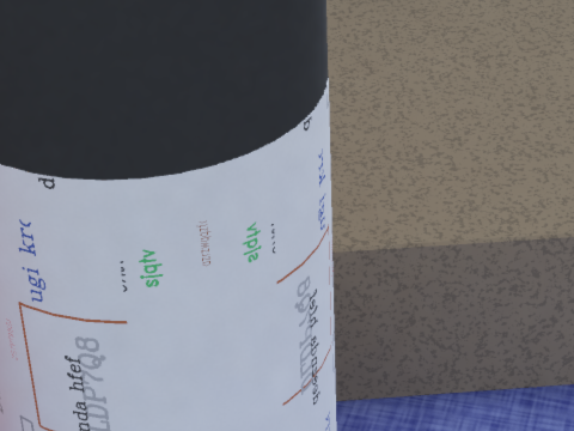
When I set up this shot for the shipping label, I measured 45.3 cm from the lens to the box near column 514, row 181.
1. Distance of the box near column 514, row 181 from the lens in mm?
The depth of the box near column 514, row 181 is 453 millimeters.
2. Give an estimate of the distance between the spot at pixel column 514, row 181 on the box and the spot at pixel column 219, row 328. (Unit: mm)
The distance from the spot at pixel column 514, row 181 on the box to the spot at pixel column 219, row 328 is 177 millimeters.
